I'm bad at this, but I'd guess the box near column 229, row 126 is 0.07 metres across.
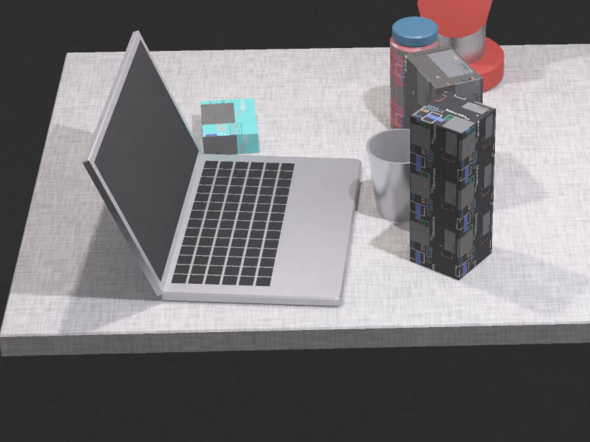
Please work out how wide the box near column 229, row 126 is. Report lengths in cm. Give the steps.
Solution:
Depth ~ 241.3 cm
Edge pixels: (202, 128), (256, 125)
Span in the image = sqrt((256 - 202)**2 + (128 - 125)**2) = 54 px
Focal length ~ 1910 px
Physical span = depth * span in the image / focal length = 241.3 * 54 / 1910 = 6.8 cm
